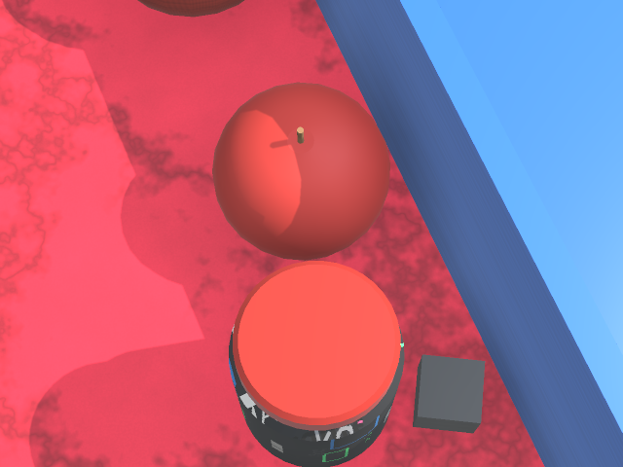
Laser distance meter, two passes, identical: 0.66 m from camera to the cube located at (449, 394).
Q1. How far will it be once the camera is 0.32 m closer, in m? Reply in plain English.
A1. That comes to 0.34 m.

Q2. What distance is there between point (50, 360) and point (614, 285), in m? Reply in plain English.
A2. The distance from point (50, 360) to point (614, 285) is 0.321 m.

